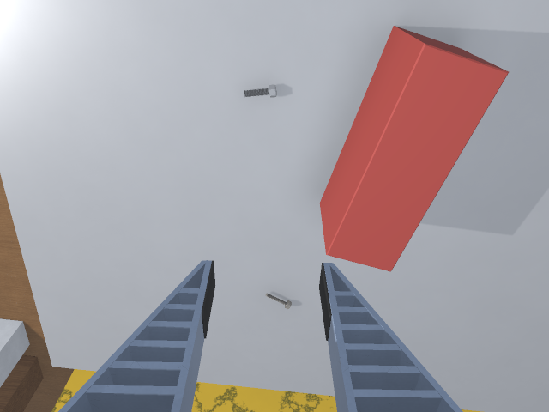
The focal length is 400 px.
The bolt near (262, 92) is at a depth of 33.8 cm.
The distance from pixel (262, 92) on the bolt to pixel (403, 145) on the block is 13 cm.
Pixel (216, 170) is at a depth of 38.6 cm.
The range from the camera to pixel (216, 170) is 38.6 cm.
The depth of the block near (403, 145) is 27.5 cm.
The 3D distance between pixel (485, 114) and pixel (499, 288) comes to 21.4 cm.
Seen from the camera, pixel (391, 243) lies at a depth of 31.9 cm.
